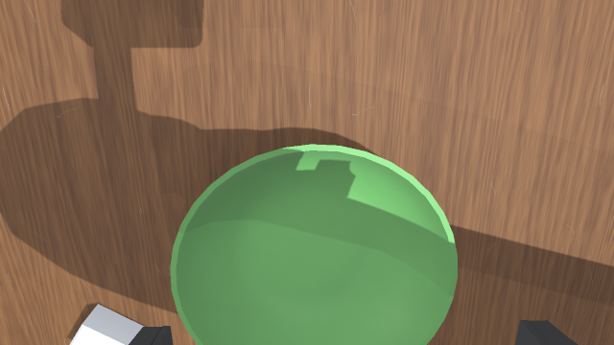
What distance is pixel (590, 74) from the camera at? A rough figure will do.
8 inches
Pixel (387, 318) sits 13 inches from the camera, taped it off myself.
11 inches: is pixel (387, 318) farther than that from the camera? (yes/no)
yes
